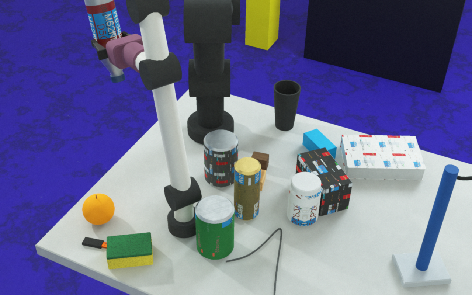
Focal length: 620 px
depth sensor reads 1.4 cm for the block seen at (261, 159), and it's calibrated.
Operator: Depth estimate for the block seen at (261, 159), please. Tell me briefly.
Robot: 1.4 cm can't be right. It looks like about 1.394 m.
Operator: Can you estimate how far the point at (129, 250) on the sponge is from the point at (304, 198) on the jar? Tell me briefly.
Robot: They're about 0.353 m apart.
